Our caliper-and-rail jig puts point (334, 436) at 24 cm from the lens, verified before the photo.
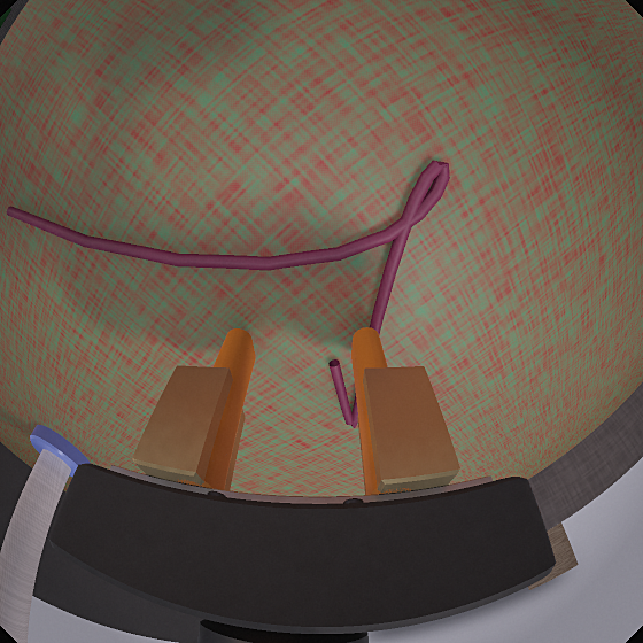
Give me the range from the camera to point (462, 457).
29.5 cm

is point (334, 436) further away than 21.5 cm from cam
yes

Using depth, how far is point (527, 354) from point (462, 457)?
17.3 cm

